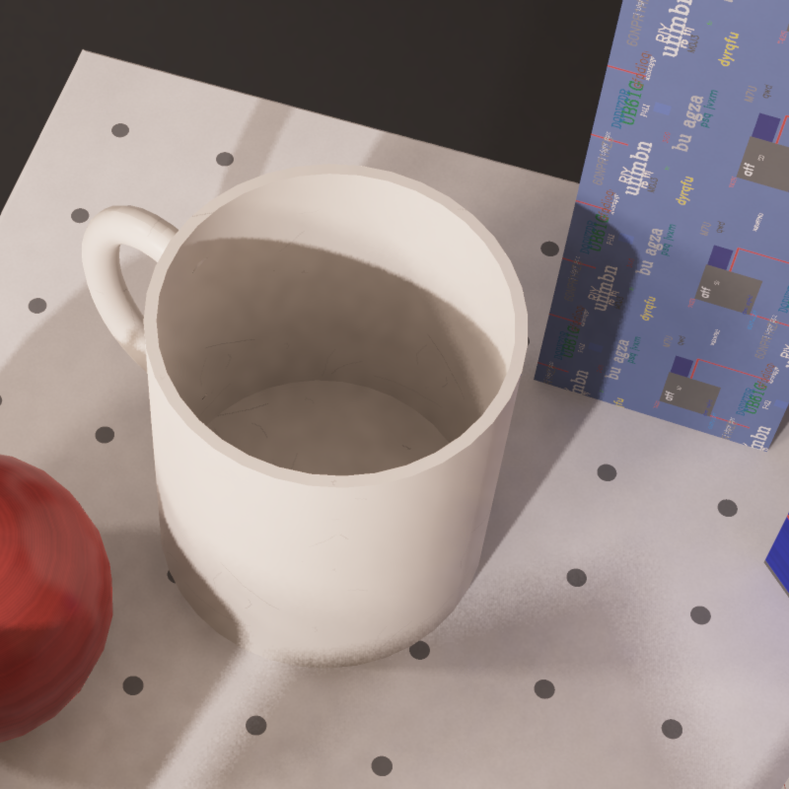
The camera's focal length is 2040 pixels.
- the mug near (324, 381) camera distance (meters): 0.58
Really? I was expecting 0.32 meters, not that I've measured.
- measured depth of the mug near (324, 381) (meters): 0.58
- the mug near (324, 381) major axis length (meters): 0.13
